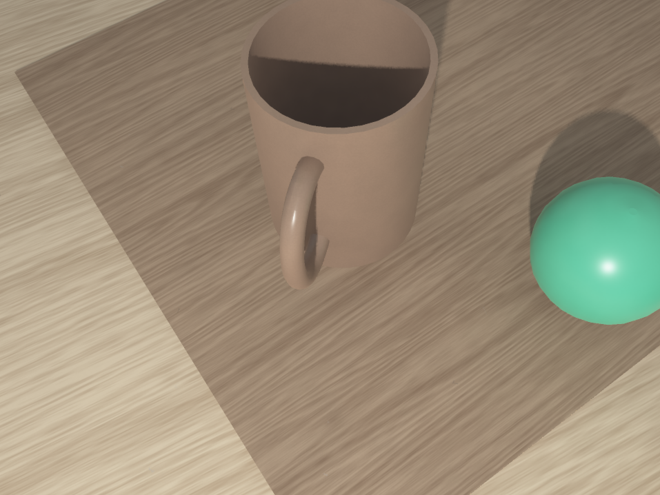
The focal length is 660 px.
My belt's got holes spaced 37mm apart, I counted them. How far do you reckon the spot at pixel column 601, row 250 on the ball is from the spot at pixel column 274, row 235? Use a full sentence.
Taking depth into account, the spot at pixel column 601, row 250 on the ball and the spot at pixel column 274, row 235 are 161mm apart.

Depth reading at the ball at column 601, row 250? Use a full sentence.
The distance between the lens and the ball at column 601, row 250 is 271mm.

